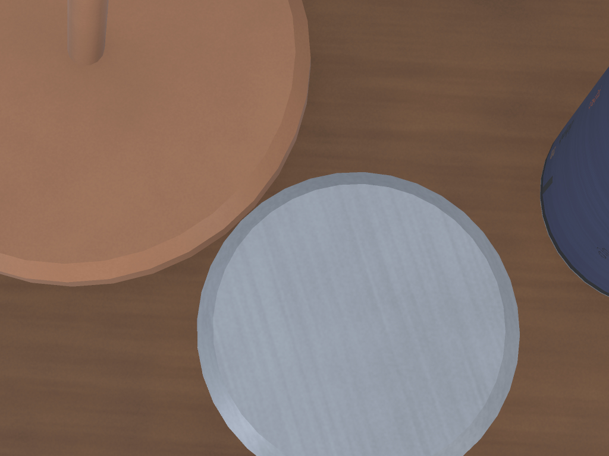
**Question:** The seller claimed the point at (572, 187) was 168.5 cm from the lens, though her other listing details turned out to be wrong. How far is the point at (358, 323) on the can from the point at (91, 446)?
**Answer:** 13.8 cm

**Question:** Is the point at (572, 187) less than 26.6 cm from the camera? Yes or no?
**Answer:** no

